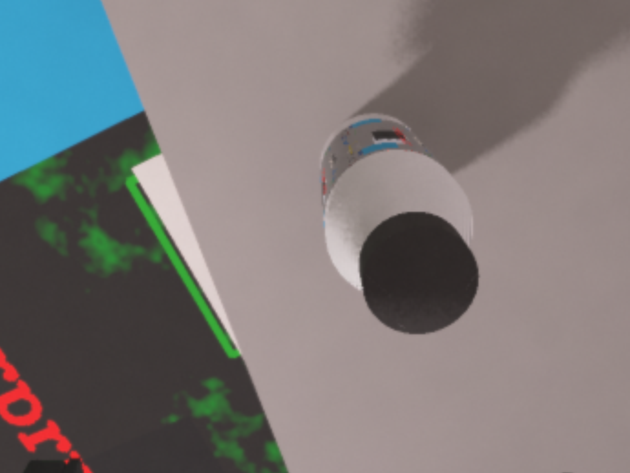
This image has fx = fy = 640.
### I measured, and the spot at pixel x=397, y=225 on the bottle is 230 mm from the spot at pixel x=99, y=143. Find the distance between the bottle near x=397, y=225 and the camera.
218 mm

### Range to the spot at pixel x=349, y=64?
367 mm

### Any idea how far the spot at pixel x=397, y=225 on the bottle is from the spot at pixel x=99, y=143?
230 mm

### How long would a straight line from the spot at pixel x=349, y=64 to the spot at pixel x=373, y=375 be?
205 mm

